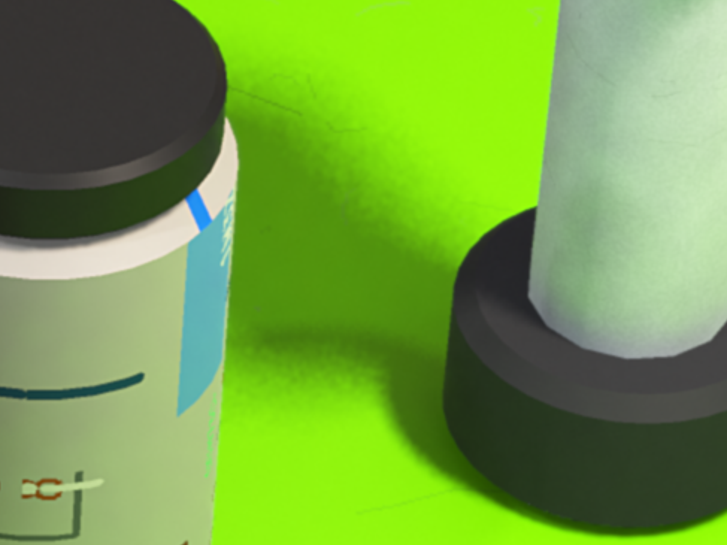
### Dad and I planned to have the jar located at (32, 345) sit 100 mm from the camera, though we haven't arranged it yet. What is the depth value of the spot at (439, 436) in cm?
127.1 cm.

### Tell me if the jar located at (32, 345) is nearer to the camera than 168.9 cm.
Yes.

